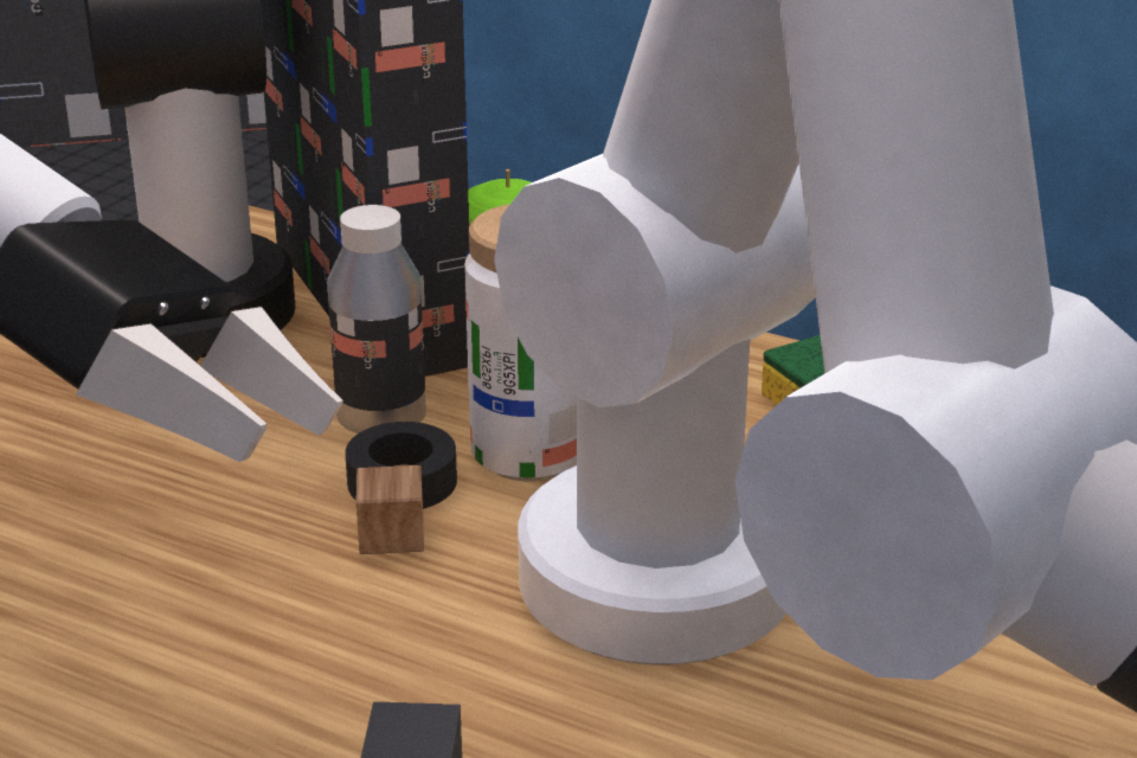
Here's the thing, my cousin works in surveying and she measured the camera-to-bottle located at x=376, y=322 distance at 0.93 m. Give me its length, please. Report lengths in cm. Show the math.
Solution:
Distance = 93.0 cm (given)
Edge pixels: (369, 205), (382, 423)
Size in pixels = sqrt((382 - 369)^2 + (423 - 205)^2) = 218 px
Focal length: about 1830 px
Actual size = distance * size in pixels / focal length = 93.0 * 218 / 1830 = 11.1 cm
